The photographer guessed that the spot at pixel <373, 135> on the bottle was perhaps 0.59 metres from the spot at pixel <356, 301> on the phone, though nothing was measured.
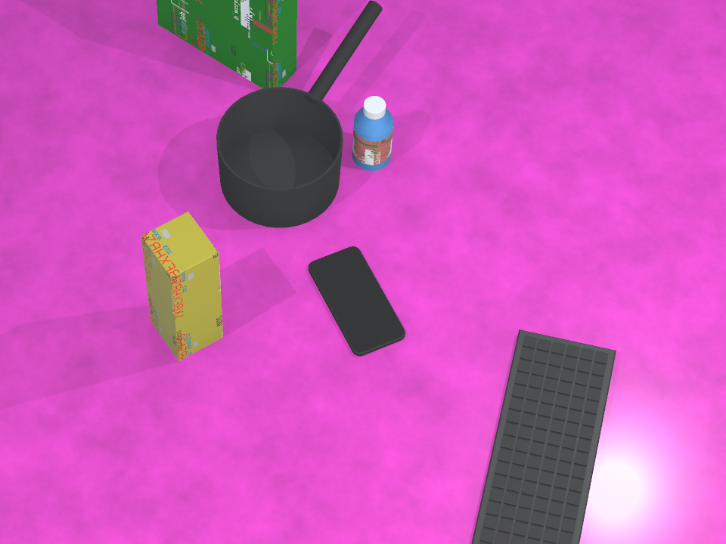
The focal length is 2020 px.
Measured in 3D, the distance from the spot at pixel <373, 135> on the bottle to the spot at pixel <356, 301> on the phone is 0.23 metres.
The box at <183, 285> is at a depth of 2.48 metres.
